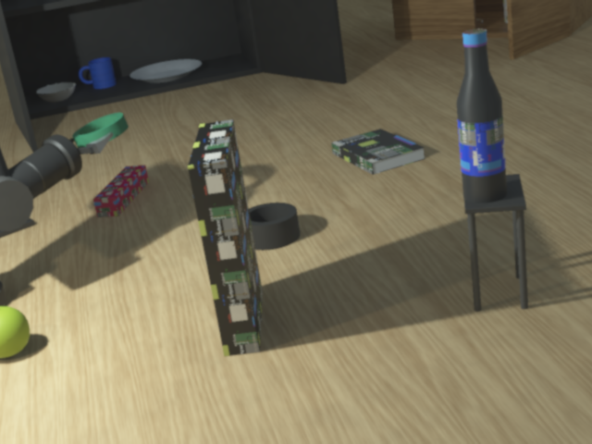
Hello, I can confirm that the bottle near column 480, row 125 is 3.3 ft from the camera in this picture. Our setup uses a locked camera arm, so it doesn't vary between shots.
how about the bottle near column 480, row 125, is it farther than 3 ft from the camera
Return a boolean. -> True
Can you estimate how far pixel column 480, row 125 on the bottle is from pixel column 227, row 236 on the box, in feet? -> Approx. 1 ft
